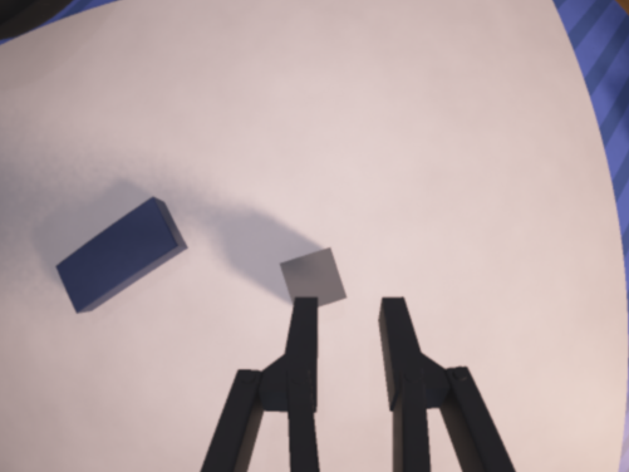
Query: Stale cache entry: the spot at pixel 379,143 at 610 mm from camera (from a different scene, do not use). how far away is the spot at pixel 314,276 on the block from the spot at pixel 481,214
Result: 98 mm
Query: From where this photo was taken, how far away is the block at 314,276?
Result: 161 mm
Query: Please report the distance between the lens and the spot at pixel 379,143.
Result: 191 mm
